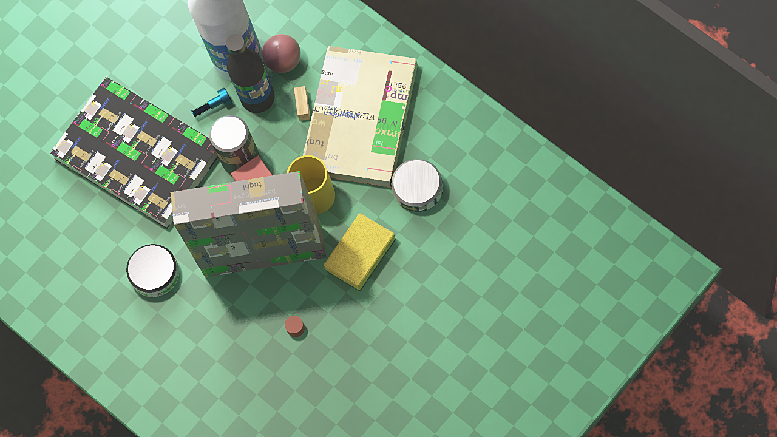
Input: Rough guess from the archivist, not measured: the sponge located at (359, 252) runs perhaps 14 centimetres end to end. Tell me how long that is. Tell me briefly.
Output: Roughly 11 centimetres.
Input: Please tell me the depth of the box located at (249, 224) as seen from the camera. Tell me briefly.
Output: 353 centimetres, roughly.
